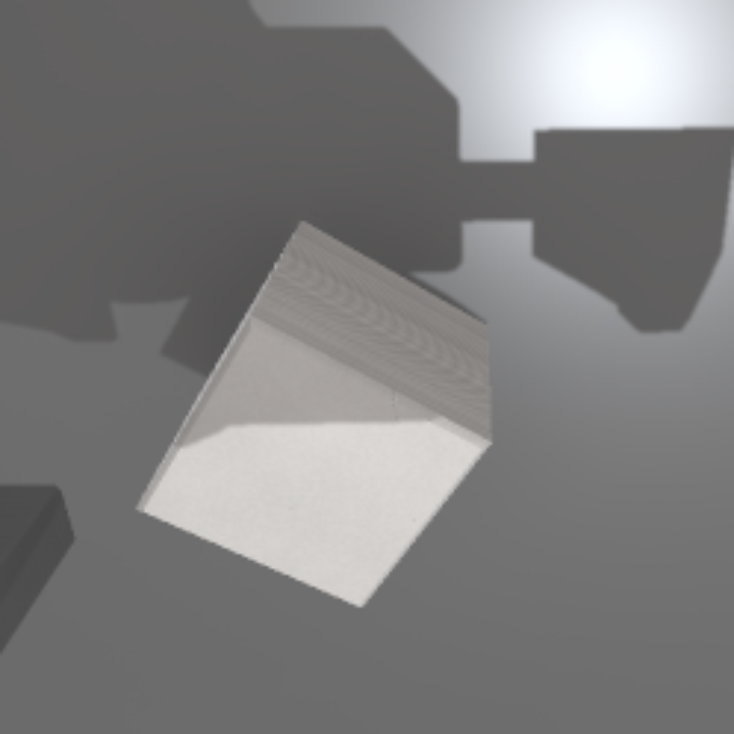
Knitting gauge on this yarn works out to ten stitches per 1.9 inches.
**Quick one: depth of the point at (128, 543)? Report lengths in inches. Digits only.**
6.9

